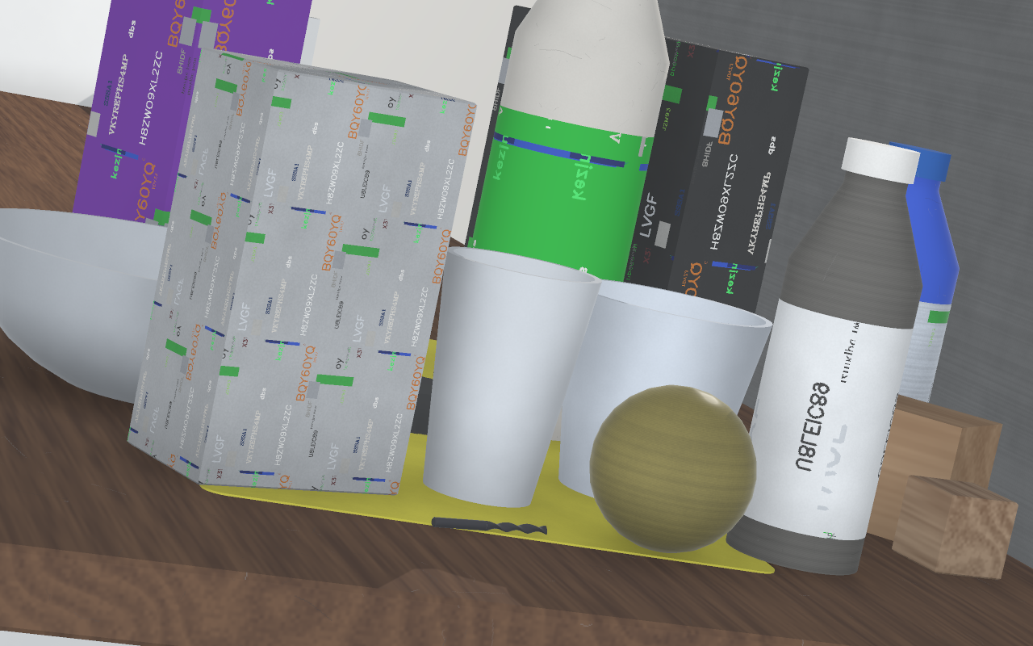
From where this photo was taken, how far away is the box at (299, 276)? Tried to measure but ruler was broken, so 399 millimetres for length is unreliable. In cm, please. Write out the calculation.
True size ≈ 16.2 cm
Edges: (261, 487), (340, 71)
Size in the image = √((340 − 261)² + (487 − 71)²) = 423 px
Focal length ≈ 2510 px
Depth = focal length × true size ÷ size in the image = 2510 × 16.2 ÷ 423 = 96.1 cm
